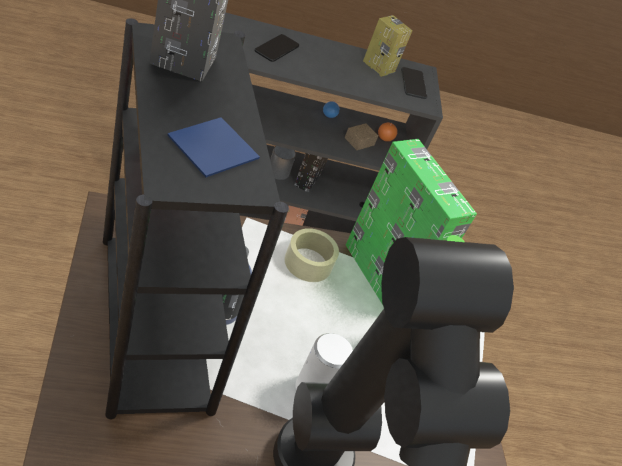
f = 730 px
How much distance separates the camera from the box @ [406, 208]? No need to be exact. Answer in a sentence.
Seen from the camera, the box @ [406, 208] lies at a depth of 130 cm.
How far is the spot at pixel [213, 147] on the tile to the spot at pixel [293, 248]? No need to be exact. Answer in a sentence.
Going straight from the spot at pixel [213, 147] on the tile to the spot at pixel [293, 248] covers 54 cm.
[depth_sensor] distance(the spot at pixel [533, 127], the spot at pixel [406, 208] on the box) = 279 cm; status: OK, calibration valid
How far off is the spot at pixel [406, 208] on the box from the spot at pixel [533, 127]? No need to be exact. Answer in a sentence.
The distance from the spot at pixel [406, 208] on the box to the spot at pixel [533, 127] is 279 cm.
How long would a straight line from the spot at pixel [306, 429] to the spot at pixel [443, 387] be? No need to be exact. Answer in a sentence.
Going straight from the spot at pixel [306, 429] to the spot at pixel [443, 387] covers 31 cm.
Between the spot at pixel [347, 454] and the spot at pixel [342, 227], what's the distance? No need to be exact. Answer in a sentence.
Going straight from the spot at pixel [347, 454] to the spot at pixel [342, 227] covers 183 cm.
